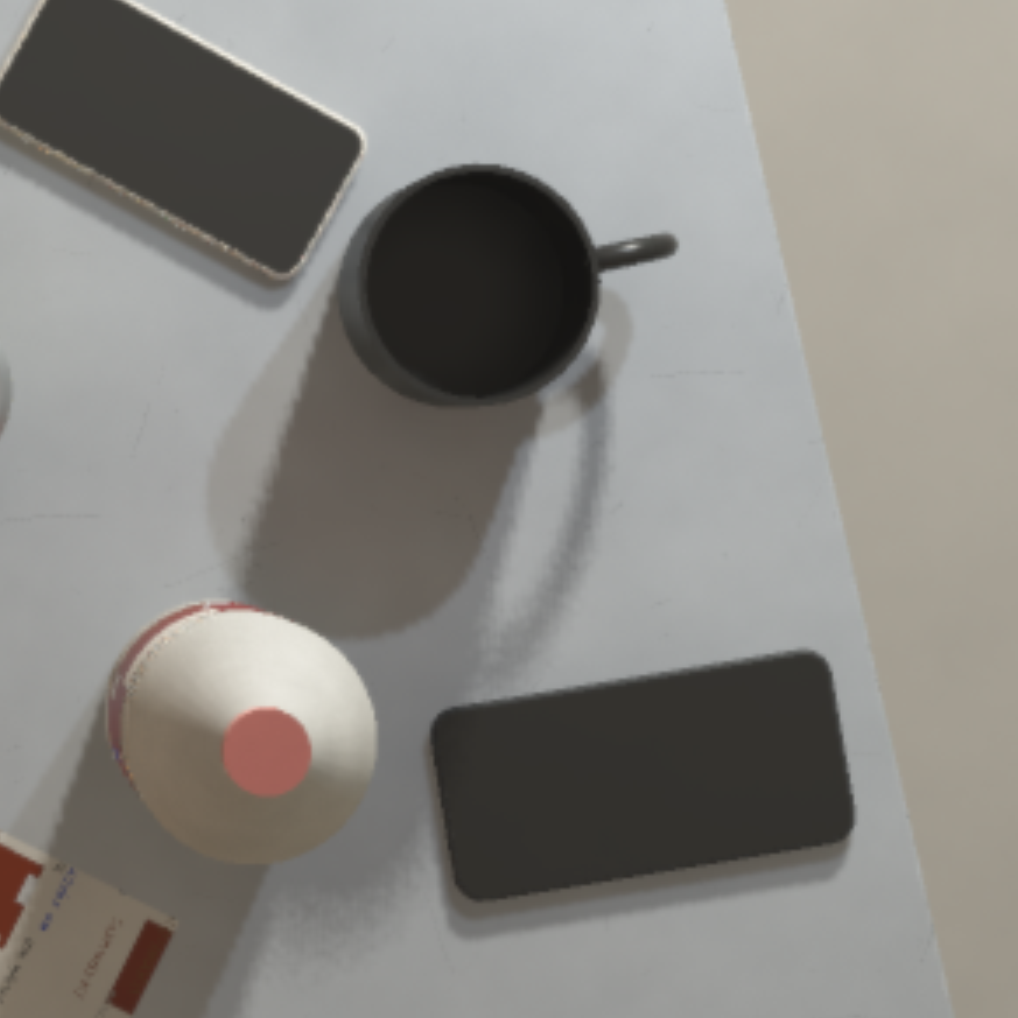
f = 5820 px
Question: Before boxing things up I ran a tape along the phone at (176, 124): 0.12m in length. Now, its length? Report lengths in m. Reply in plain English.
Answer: 0.12m.

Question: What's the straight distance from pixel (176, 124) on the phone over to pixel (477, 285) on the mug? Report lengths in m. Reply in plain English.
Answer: Straight line: 0.12m.

